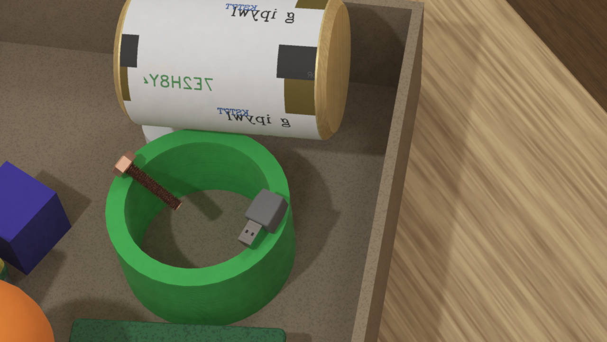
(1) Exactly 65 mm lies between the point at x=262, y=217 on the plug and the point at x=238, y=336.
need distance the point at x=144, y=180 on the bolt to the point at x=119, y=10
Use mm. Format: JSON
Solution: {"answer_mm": 135}
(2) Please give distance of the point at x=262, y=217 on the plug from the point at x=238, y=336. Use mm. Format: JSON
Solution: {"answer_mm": 65}
